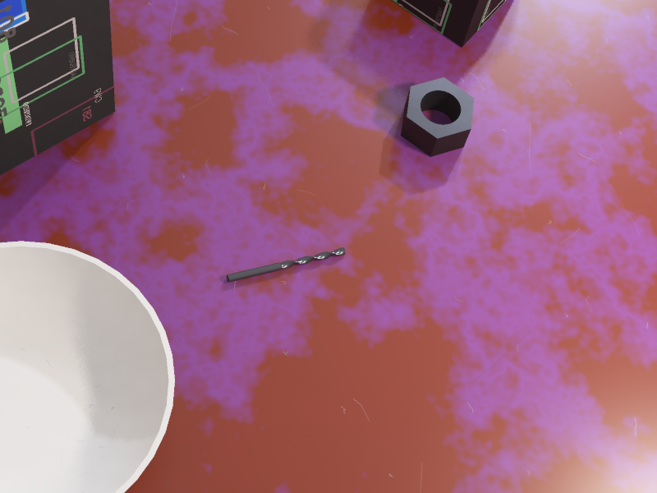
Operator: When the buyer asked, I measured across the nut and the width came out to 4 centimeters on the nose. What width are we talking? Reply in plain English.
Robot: 4 centimeters wide.
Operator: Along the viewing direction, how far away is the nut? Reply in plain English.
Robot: That's 72 centimeters.
